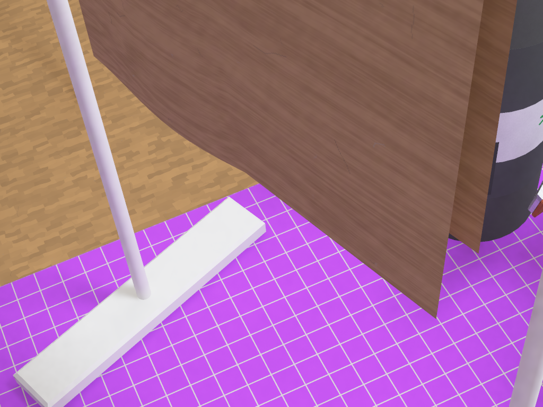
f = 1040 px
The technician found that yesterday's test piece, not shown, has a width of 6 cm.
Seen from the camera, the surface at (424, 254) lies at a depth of 30 cm.
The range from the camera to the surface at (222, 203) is 61 cm.
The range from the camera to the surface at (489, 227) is 58 cm.
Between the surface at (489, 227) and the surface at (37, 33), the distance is 165 cm.
